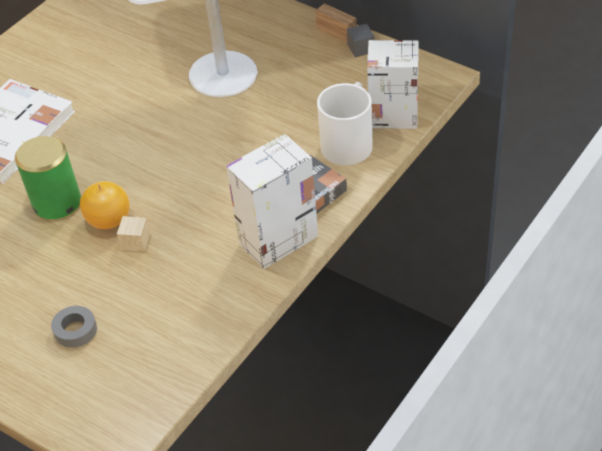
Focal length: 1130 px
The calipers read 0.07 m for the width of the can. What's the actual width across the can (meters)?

0.07 m

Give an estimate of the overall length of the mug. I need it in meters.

approx. 0.12 m

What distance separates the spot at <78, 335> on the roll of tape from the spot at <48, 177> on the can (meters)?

approx. 0.25 m

